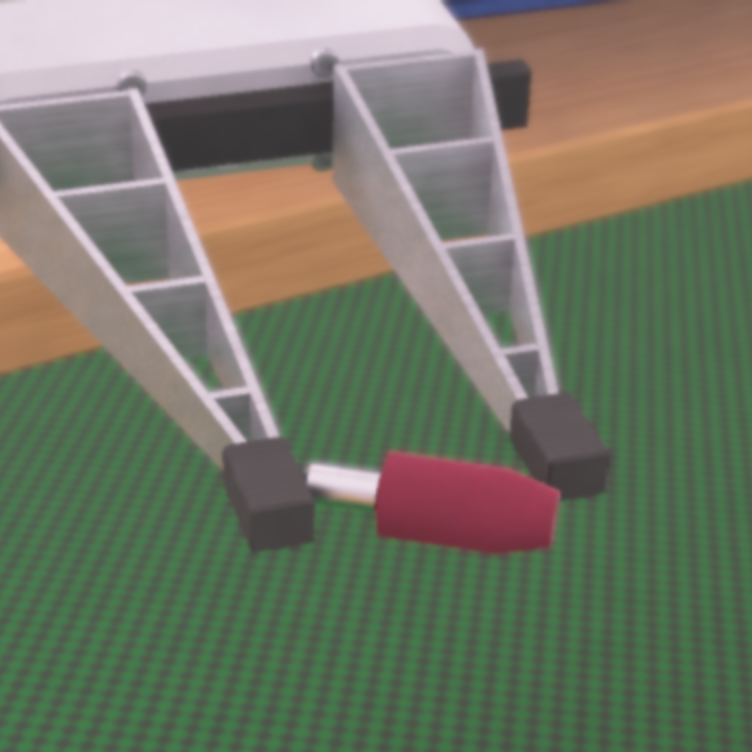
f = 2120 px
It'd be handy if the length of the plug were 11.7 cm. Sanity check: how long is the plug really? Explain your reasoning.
Distance from the camera ~ 28.0 cm
Edge pixels: (307, 481), (554, 519)
Size in pixels = sqrt((554 - 307)**2 + (519 - 481)**2) = 250 px
True size = distance from the camera * size in pixels / focal length = 28.0 * 250 / 2120 = 3.3 cm
